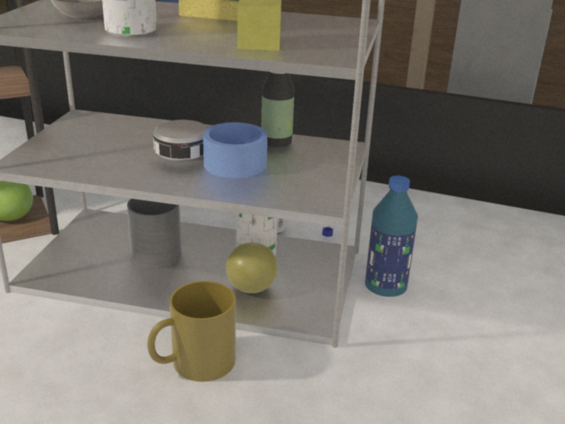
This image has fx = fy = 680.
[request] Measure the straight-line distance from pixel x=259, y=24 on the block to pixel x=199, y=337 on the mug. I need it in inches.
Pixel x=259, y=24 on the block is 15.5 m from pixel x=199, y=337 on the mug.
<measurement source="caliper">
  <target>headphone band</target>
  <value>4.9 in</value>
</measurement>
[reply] I think there's been a mix-up: it looks like 15.5 in, not 15.5 m.
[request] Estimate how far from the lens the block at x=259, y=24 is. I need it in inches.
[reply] The depth is 32.1 in.
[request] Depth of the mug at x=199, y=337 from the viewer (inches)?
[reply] The mug at x=199, y=337 sits about 33.7 in away.
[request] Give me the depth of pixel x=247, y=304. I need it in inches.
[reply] Somewhere near 40.2 in.
